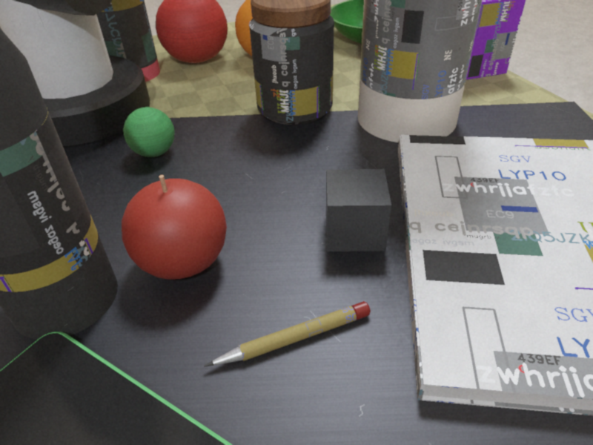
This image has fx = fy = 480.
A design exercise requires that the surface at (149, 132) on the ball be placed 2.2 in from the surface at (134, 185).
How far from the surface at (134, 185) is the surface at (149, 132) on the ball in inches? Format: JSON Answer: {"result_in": 1.7}
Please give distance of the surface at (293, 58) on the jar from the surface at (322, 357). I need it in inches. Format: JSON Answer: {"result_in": 9.7}
